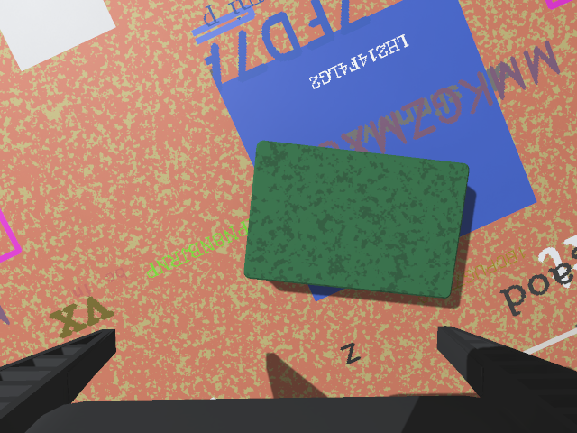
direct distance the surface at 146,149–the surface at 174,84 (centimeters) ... 3.7
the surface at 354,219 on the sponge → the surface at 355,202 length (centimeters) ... 0.8
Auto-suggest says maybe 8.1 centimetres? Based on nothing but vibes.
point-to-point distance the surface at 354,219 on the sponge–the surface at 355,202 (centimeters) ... 0.8
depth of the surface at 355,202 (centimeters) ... 19
